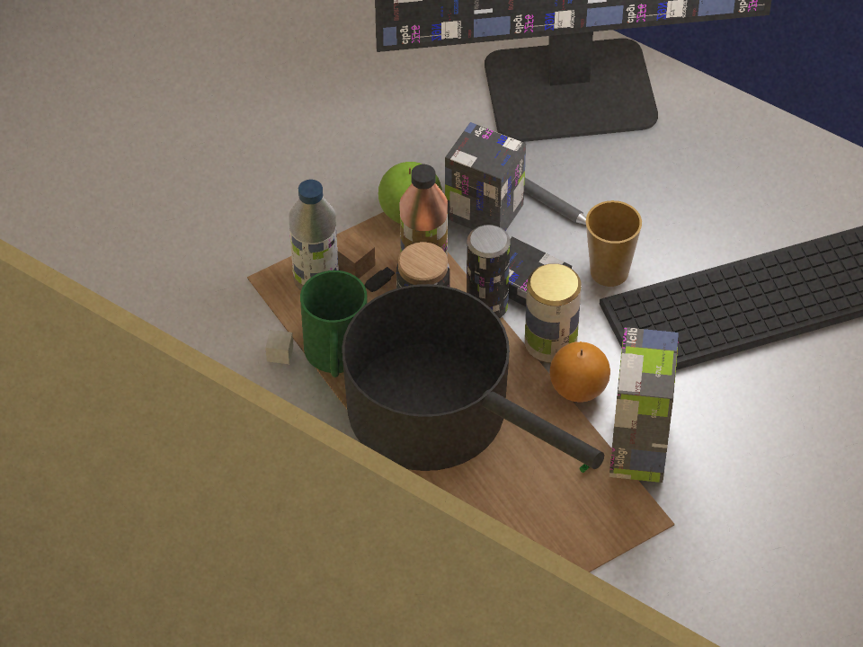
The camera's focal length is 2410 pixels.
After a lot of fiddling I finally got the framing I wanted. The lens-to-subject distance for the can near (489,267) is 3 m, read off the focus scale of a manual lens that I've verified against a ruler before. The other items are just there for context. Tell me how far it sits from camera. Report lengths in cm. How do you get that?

Distance from the camera ~ 300.0 cm (from the question)
So the depth is 300.0 cm.
